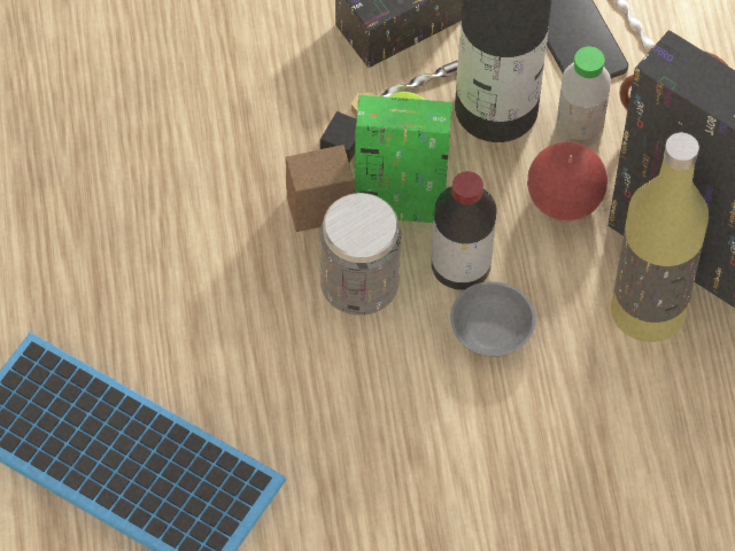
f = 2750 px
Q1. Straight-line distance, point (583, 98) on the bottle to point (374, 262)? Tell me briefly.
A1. Straight-line distance, point (583, 98) on the bottle to point (374, 262): 0.29 m.

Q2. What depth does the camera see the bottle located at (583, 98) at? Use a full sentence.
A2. Relative to the camera, the bottle located at (583, 98) sits at a depth of 2.79 m.

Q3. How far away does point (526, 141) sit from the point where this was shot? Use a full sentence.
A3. Point (526, 141) has a depth from the camera of 2.87 m.

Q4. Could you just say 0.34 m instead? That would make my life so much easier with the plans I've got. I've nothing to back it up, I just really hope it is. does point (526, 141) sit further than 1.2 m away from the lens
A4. Yes

